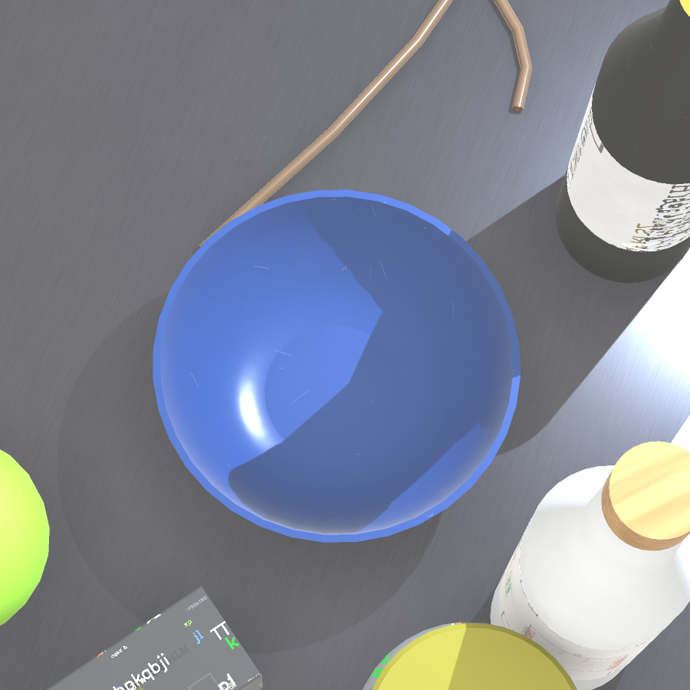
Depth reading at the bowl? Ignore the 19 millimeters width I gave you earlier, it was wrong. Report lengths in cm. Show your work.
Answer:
Physical size ~ 14.4 cm
Opposite edges: (153, 366), (520, 366)
Size in the image = 520 - 153 = 367 px
Focal length ~ 2130 px
Depth = focal length * physical size / size in the image = 2130 * 14.4 / 367 = 83.6 cm
